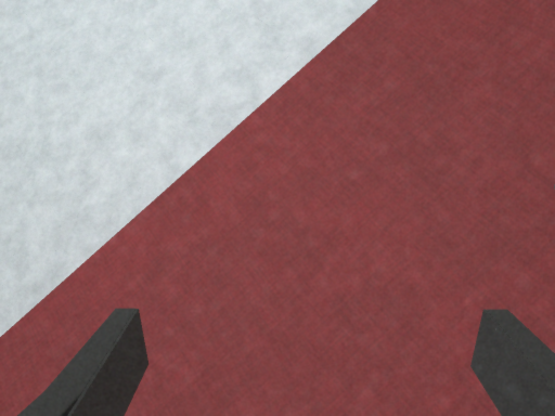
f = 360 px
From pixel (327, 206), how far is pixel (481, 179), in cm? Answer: 6.4 cm
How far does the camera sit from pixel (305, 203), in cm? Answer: 16.2 cm
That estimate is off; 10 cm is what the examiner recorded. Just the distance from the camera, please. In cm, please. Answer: 10 cm
